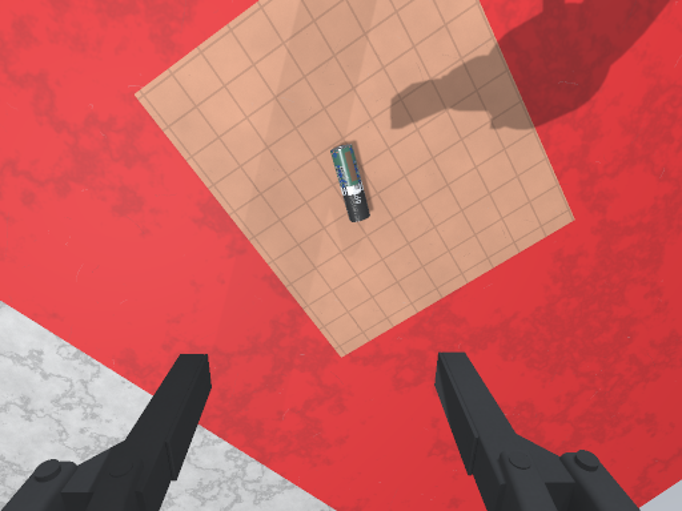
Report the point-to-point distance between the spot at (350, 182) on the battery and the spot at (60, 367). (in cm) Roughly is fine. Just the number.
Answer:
152
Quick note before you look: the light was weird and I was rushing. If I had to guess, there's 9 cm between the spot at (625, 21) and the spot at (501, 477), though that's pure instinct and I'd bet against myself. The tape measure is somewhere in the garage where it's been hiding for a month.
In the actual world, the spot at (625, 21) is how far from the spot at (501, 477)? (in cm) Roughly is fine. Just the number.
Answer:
44
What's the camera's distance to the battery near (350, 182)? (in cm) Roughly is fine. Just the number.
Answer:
39
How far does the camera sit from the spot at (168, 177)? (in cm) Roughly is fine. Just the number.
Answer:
39
